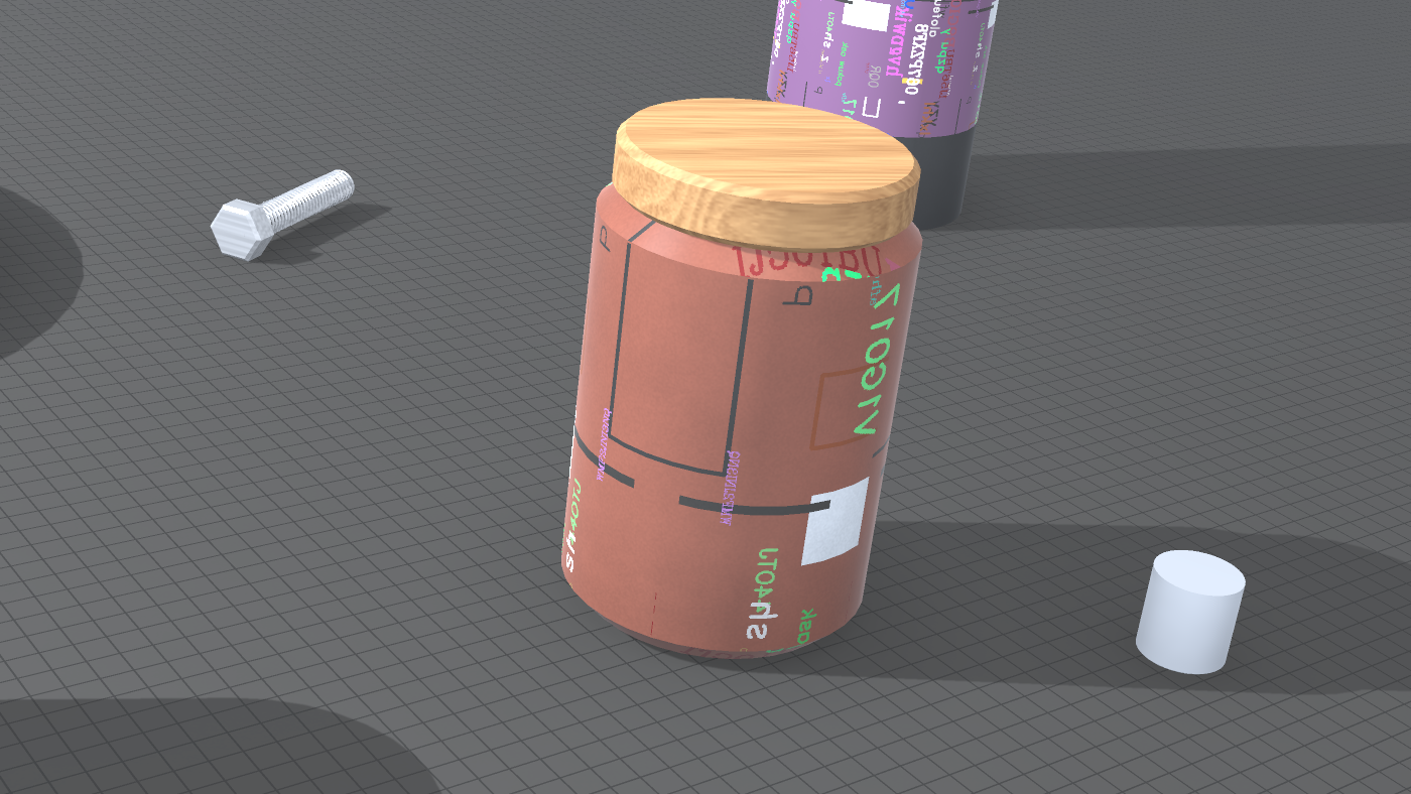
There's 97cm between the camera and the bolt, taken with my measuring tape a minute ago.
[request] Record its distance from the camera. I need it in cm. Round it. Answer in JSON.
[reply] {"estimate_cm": 97}
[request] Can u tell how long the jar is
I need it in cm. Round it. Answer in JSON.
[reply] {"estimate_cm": 19}
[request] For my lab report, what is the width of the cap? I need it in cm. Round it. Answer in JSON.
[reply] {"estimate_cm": 3}
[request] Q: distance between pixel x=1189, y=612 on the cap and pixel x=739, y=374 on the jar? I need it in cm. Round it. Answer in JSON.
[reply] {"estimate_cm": 19}
